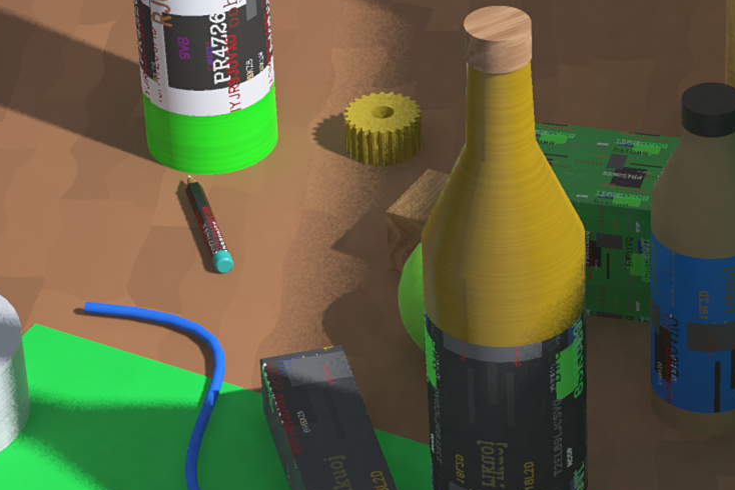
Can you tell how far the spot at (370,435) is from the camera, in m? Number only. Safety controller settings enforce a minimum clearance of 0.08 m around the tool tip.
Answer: 1.76
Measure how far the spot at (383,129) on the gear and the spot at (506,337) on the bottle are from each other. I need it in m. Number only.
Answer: 0.41
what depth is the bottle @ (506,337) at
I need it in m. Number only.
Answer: 1.62
